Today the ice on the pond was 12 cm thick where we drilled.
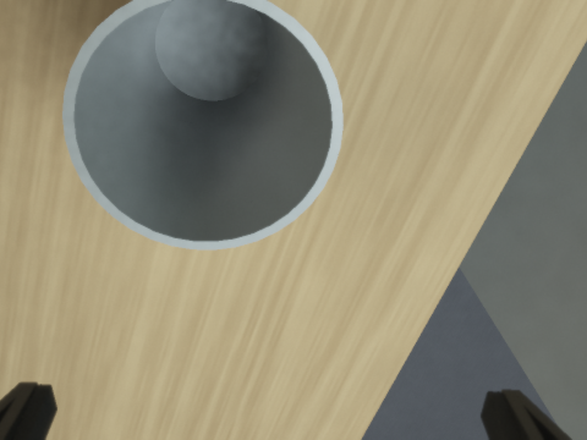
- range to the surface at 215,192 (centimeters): 20
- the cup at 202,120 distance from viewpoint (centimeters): 24
